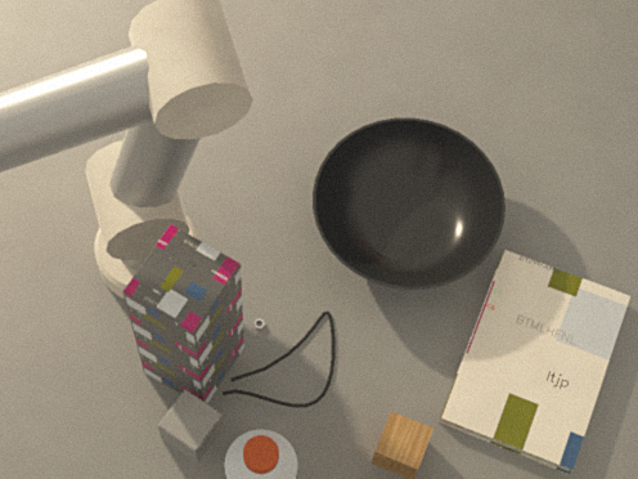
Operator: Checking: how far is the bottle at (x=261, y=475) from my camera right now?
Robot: It's 1068 mm away.
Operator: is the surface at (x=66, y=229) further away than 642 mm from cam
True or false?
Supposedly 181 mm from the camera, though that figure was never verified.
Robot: true
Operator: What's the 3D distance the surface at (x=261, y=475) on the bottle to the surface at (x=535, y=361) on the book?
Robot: Roughly 307 mm.
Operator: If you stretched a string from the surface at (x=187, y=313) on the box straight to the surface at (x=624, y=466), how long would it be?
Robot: Roughly 448 mm.
